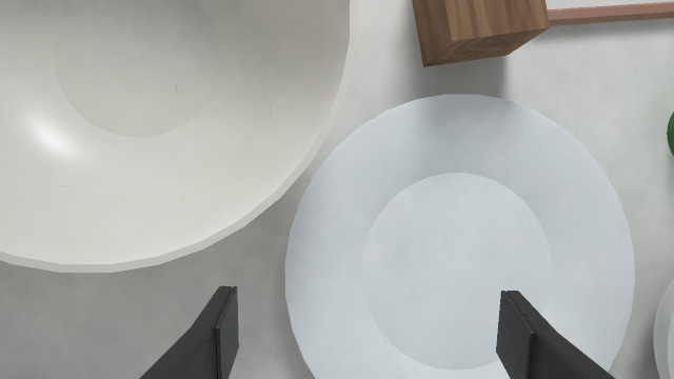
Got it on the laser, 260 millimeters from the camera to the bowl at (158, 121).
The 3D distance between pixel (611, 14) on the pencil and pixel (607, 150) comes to 68 millimeters.
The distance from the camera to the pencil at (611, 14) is 284 millimeters.
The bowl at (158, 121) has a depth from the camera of 260 millimeters.
